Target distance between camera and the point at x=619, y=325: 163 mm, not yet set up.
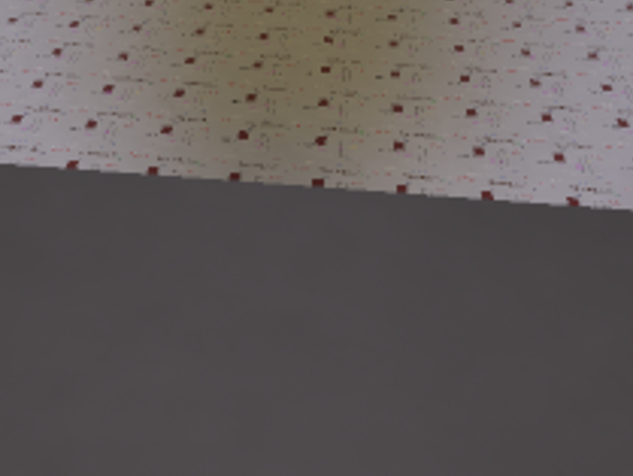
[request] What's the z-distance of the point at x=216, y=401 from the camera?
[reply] roughly 283 mm
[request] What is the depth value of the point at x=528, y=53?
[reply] roughly 2695 mm
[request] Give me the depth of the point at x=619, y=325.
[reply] roughly 336 mm
